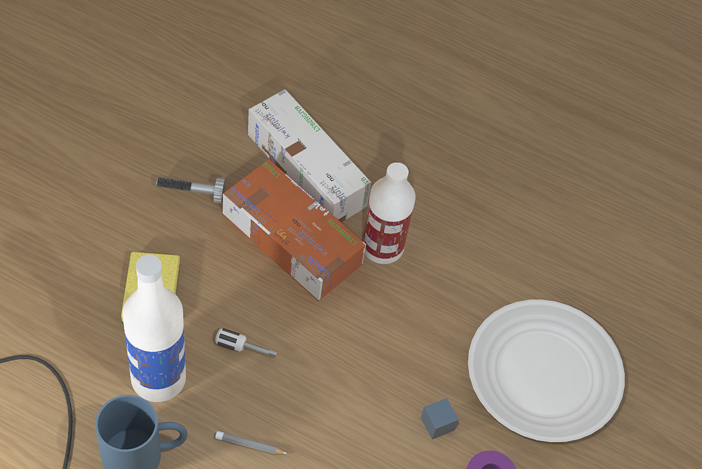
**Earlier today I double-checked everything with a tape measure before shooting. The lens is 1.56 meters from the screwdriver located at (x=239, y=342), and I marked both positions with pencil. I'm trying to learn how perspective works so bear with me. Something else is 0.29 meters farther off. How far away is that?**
1.85 meters

